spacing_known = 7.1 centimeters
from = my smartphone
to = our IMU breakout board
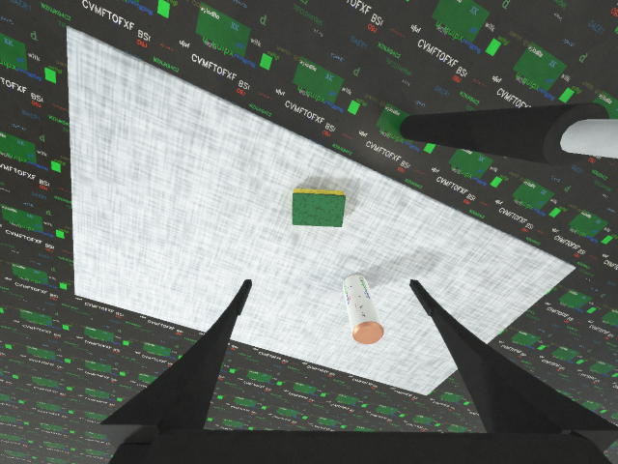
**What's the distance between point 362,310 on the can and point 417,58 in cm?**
91.7

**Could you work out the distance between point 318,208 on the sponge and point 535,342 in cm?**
197

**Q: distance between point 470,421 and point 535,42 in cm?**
259.5

